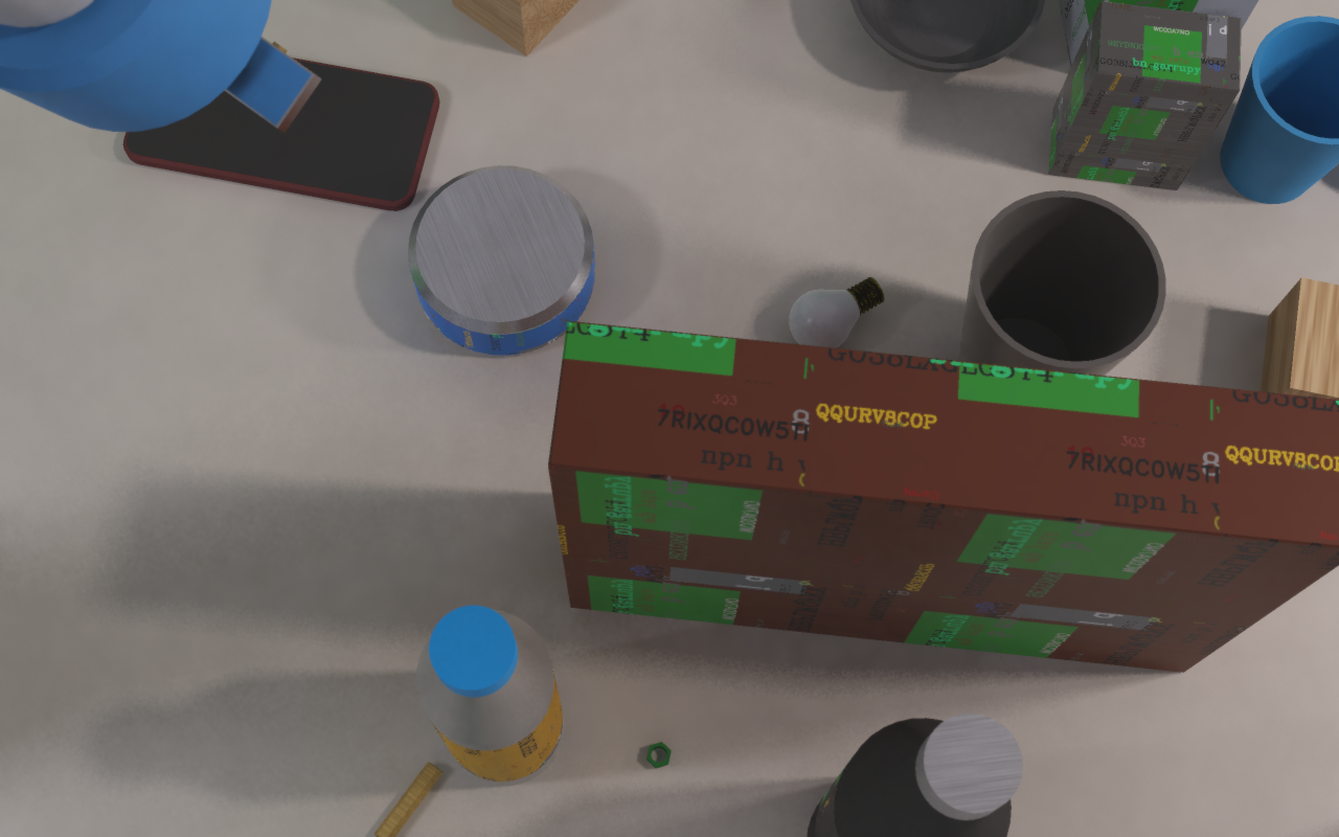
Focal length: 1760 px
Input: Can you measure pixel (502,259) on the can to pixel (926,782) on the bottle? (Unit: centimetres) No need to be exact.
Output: Between pixel (502,259) on the can and pixel (926,782) on the bottle, the distance is 36 cm.
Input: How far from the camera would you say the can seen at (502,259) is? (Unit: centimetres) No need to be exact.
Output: Along the camera's viewing axis, the can seen at (502,259) is 80 cm out.
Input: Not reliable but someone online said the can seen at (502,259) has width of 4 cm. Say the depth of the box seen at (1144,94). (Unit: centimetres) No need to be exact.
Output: The box seen at (1144,94) has a depth from the camera of 78 cm.
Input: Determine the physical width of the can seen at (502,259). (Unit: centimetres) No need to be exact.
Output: Measured across, the can seen at (502,259) comes to 8 cm.
